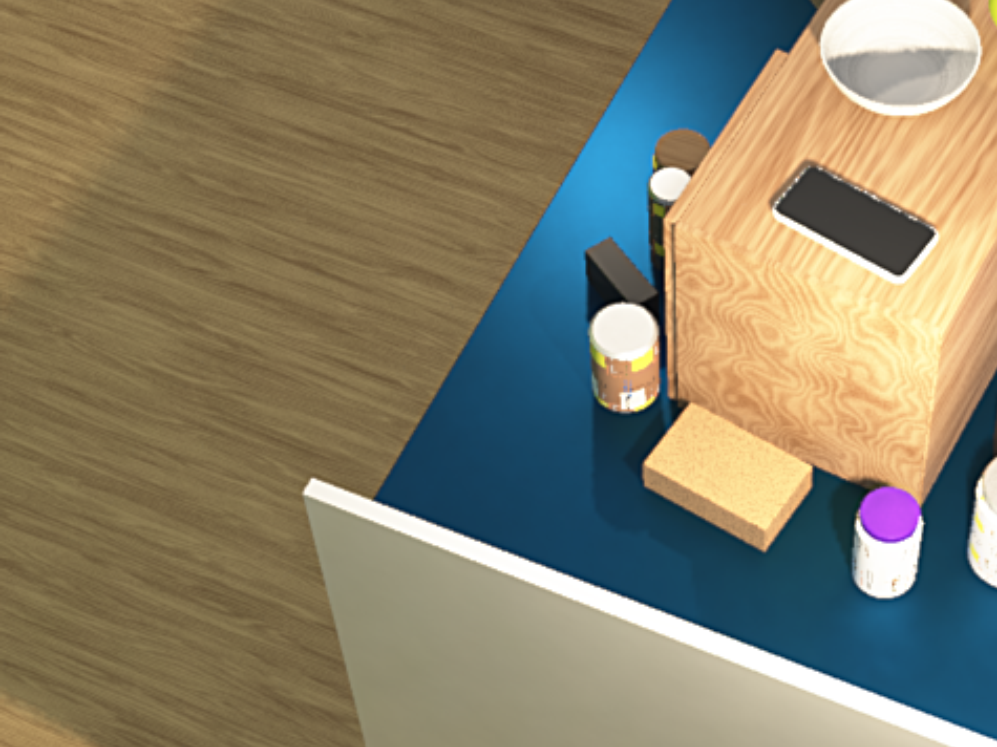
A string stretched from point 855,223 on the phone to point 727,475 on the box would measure 1.1 ft.
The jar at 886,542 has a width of 0.2 ft.
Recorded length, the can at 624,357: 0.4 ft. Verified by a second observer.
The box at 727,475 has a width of 0.3 ft.
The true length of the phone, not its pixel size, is 0.5 ft.
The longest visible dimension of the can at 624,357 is 0.4 ft.
